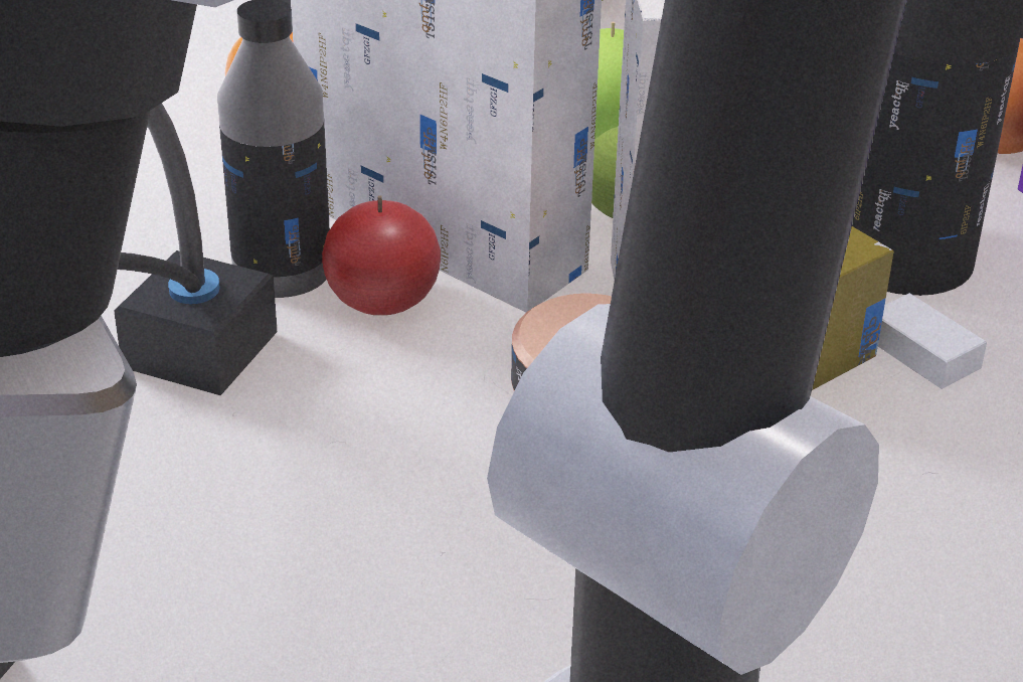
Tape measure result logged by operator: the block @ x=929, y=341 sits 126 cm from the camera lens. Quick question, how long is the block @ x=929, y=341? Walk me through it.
Depth = 126.0 cm (from the question)
Edge pixels: (883, 314), (974, 371)
Apparent size = sqrt((974 - 883)**2 + (371 - 314)**2) = 107 px
Focal length ~ 1680 px
Real size = depth * apparent size / focal length = 126.0 * 107 / 1680 = 8.0 cm
